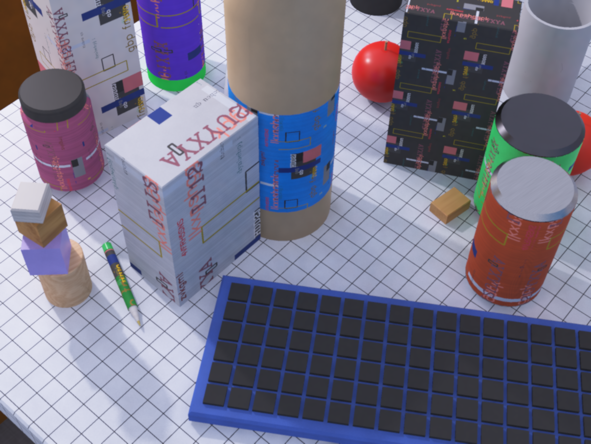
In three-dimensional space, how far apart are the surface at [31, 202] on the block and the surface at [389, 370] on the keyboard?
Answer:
299 mm
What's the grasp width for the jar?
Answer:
59 mm
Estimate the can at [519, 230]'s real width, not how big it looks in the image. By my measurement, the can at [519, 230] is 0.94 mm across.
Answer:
About 64 mm, going by the photo. Is 0.94 mm a typo?
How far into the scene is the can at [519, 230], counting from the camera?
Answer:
659 mm
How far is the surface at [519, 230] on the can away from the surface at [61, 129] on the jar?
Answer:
386 mm
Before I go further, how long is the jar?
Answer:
111 mm
